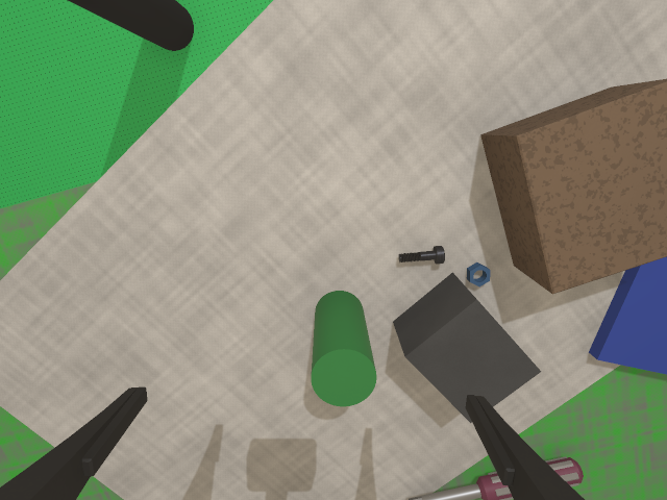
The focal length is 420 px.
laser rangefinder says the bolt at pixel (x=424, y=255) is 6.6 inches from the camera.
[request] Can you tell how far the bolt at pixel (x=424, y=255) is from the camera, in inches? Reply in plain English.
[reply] Depth: 6.6 inches.
